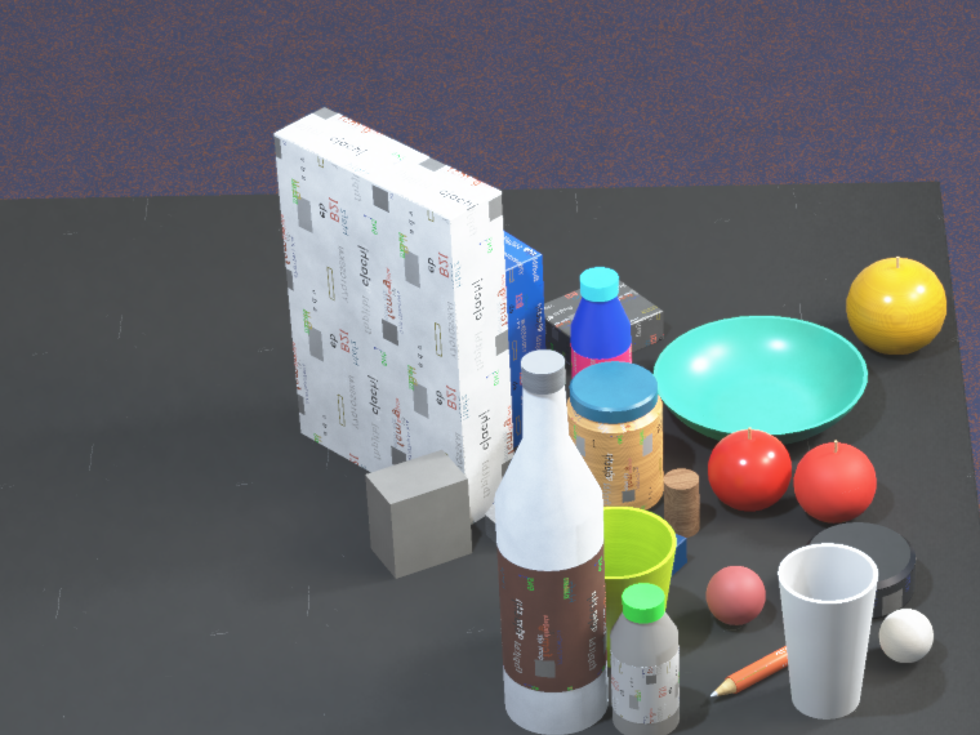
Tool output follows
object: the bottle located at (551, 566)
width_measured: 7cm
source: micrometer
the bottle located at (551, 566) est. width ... 7cm
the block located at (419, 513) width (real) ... 7cm
